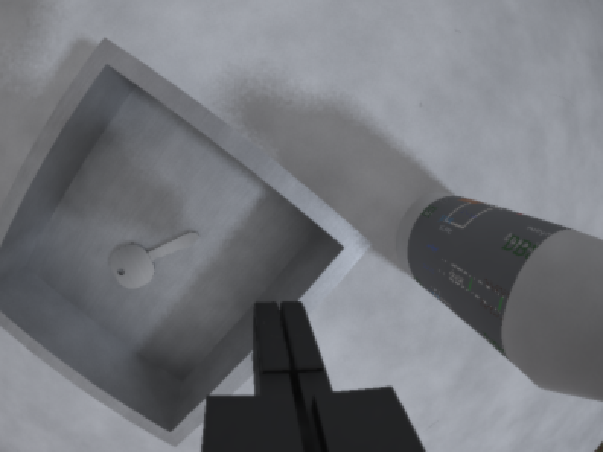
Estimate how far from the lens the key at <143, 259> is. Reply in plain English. The key at <143, 259> is at a depth of 6.6 in.
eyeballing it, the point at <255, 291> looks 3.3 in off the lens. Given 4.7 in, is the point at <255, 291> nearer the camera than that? no
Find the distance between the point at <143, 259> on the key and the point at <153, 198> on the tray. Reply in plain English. Between the point at <143, 259> on the key and the point at <153, 198> on the tray, the distance is 1.2 in.
